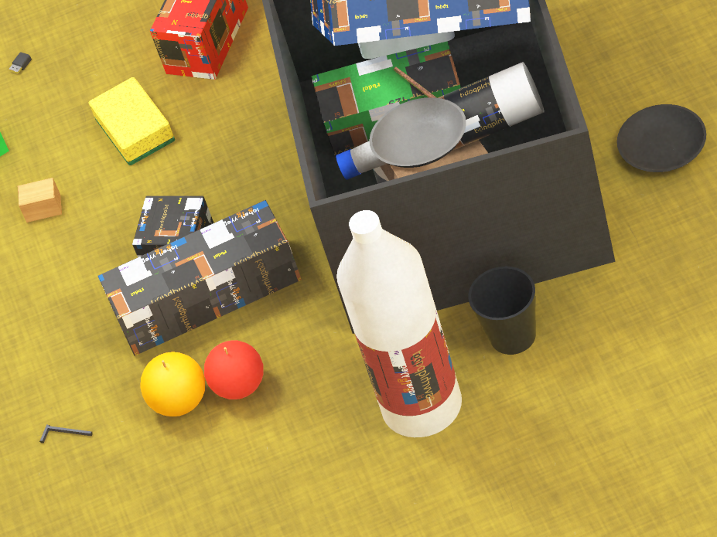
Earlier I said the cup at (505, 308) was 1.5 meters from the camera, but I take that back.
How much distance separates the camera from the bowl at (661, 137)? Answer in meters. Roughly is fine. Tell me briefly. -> It's roughly 3.1 meters from the lens.
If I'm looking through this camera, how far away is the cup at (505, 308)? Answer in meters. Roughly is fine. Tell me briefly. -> Maybe 2.9 meters.
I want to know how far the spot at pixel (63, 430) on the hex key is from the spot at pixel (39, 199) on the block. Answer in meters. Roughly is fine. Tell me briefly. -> Just about 0.3 meters.
